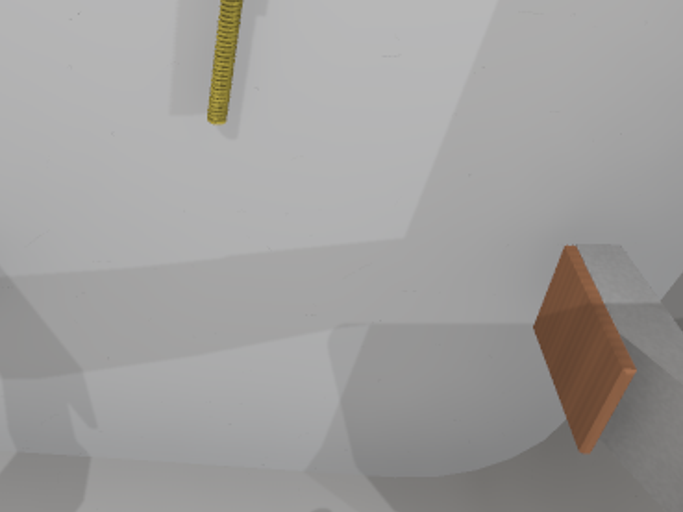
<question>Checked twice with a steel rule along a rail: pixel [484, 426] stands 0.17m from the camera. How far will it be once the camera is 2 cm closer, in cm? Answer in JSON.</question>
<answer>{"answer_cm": 15}</answer>
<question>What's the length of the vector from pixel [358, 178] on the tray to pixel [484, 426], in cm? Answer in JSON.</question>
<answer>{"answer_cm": 8.1}</answer>
